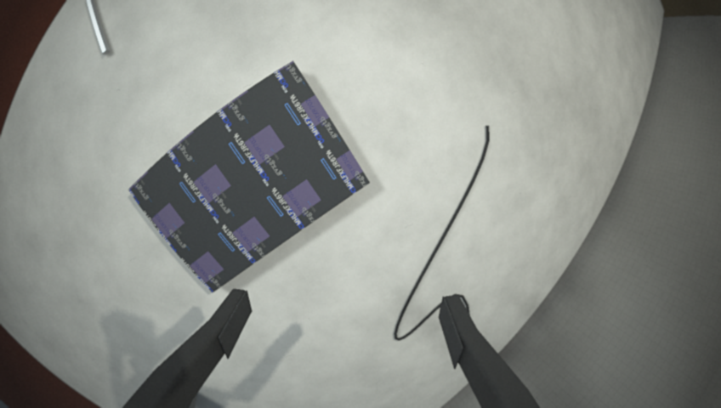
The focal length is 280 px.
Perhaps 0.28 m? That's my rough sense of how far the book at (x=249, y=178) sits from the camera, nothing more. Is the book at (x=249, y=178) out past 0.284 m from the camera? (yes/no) no
